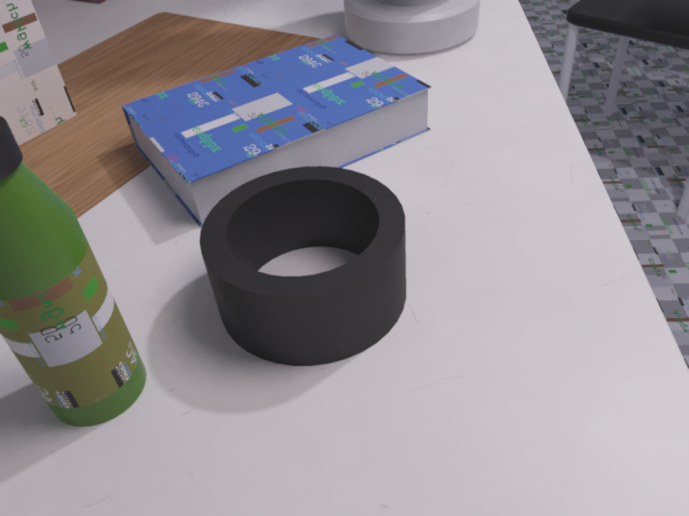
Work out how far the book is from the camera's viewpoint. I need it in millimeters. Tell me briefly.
Approximately 416 mm.
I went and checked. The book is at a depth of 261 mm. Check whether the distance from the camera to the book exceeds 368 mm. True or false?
False.
